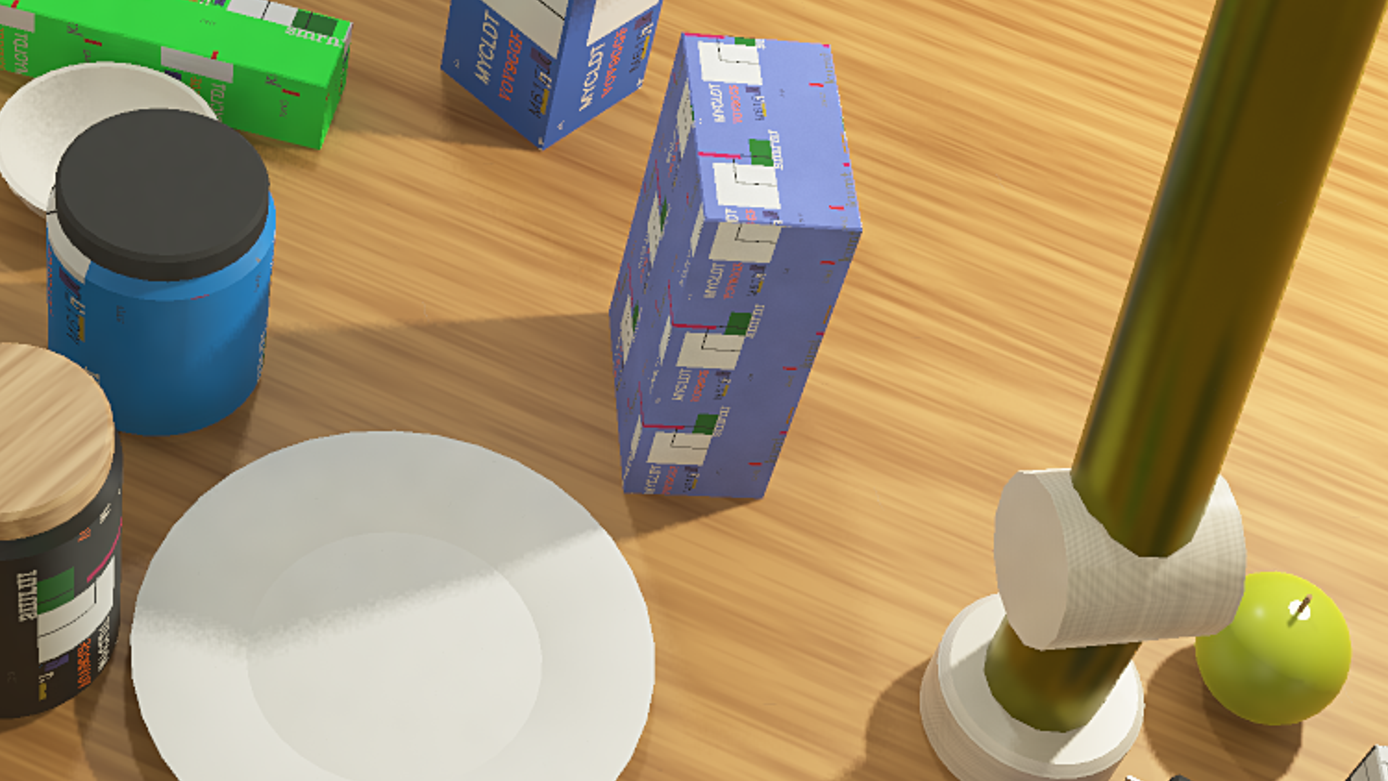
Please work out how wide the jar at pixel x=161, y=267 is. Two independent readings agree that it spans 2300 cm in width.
2300 cm can't be right. It looks like about 8.5 cm.
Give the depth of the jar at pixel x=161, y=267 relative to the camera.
87.1 cm
